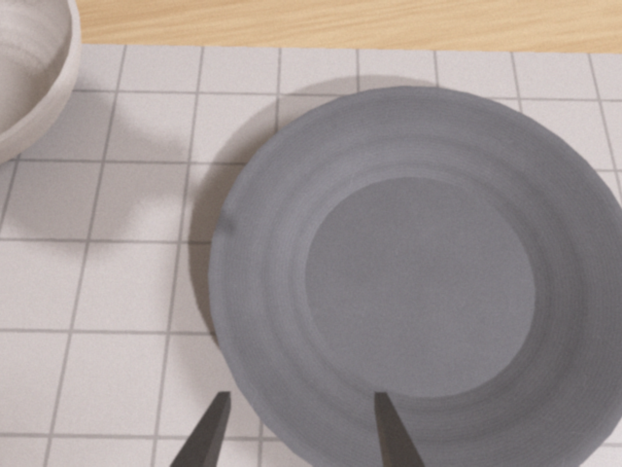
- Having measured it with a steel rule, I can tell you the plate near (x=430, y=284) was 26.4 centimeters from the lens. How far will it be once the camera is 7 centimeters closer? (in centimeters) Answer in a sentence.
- That would be 19.4 centimeters.
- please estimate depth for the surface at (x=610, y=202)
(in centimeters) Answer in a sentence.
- The surface at (x=610, y=202) has a depth from the camera of 25.9 centimeters.
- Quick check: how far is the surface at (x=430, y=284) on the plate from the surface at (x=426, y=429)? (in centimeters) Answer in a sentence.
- The 3D distance between the surface at (x=430, y=284) on the plate and the surface at (x=426, y=429) comes to 6.8 centimeters.
